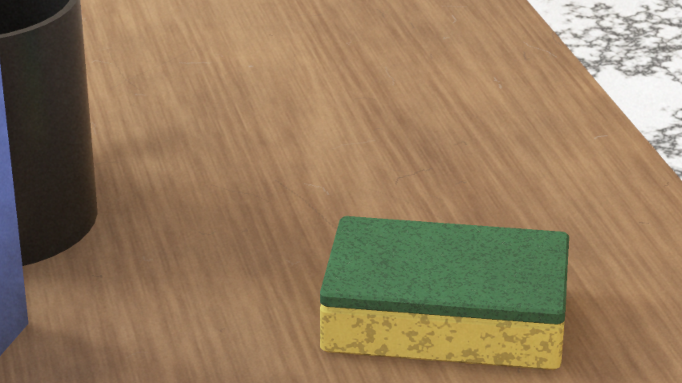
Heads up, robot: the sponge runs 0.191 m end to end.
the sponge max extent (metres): 0.191
